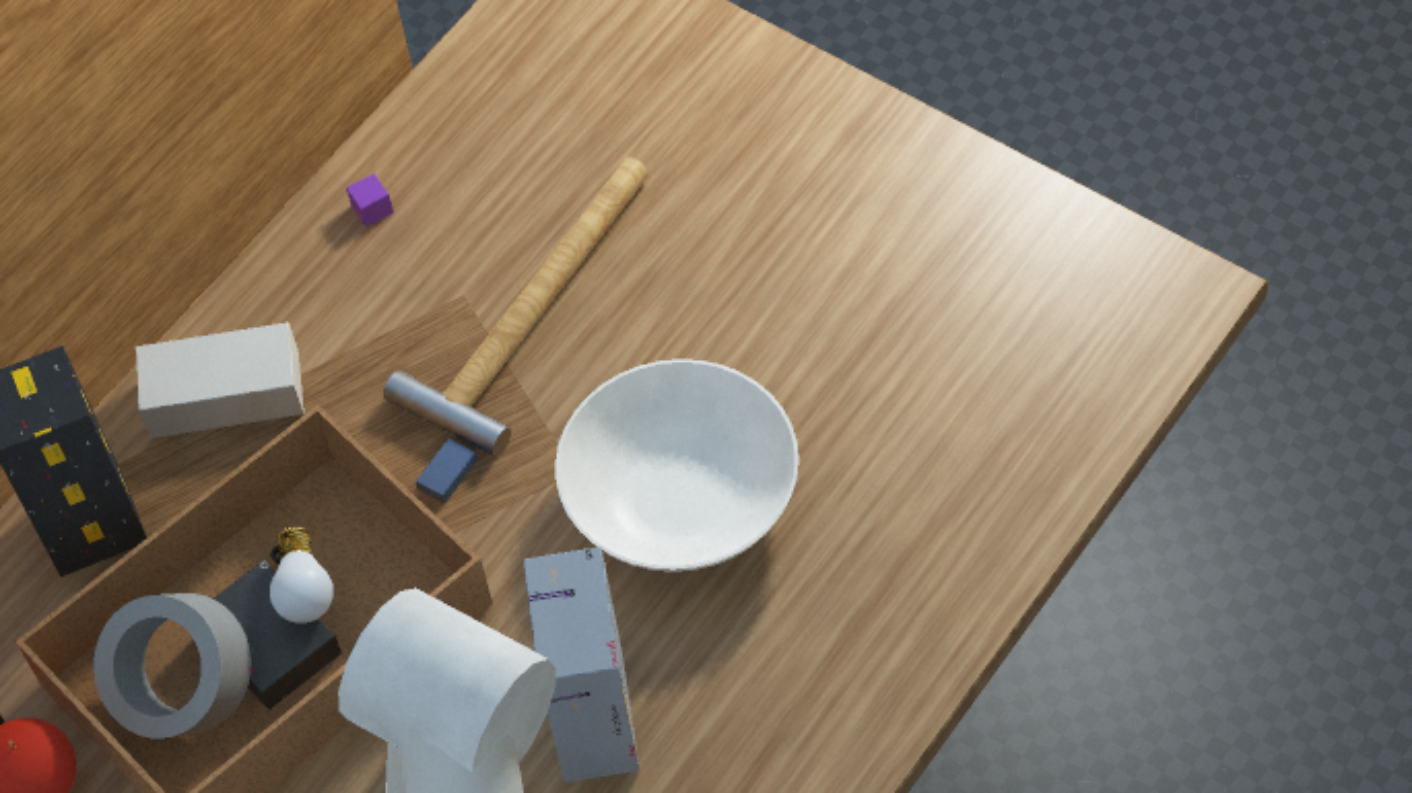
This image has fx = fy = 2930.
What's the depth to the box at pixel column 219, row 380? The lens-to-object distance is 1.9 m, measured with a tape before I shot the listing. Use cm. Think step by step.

Depth = 190.0 cm (as stated)
So the depth is 190.0 cm.
